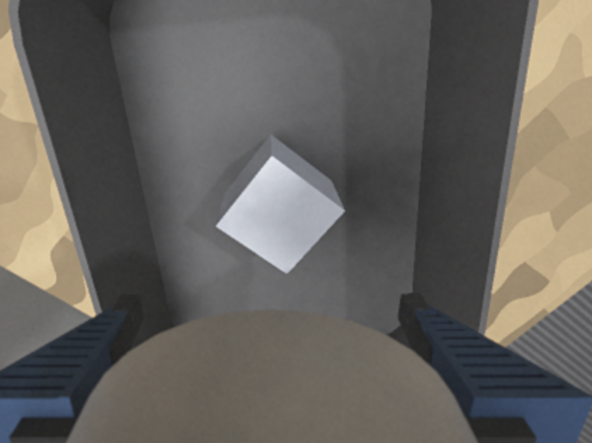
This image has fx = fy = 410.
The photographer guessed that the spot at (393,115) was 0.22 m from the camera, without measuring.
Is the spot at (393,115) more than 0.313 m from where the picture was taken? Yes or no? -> no
